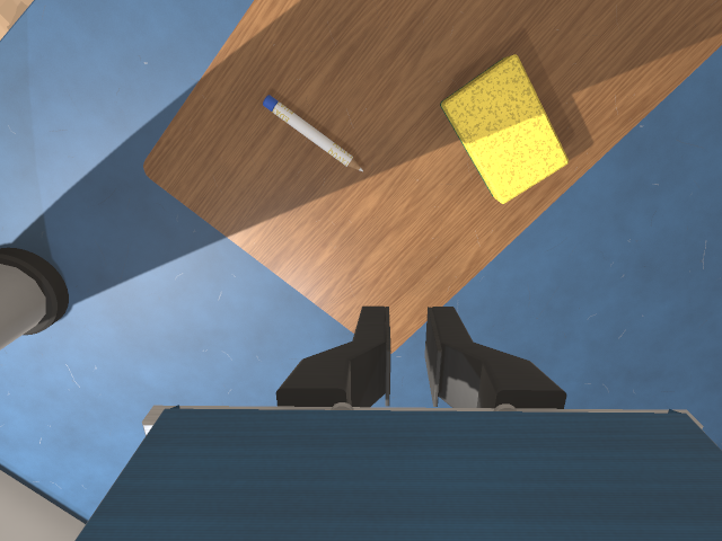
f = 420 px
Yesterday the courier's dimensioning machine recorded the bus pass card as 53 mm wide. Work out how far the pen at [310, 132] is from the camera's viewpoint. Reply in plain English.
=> The z-distance from the camera to the pen at [310, 132] is 371 mm.
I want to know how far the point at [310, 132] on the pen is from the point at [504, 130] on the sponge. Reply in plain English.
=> Going straight from the point at [310, 132] on the pen to the point at [504, 130] on the sponge covers 166 mm.
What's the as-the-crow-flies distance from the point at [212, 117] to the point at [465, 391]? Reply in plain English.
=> Straight-line distance, the point at [212, 117] to the point at [465, 391]: 354 mm.
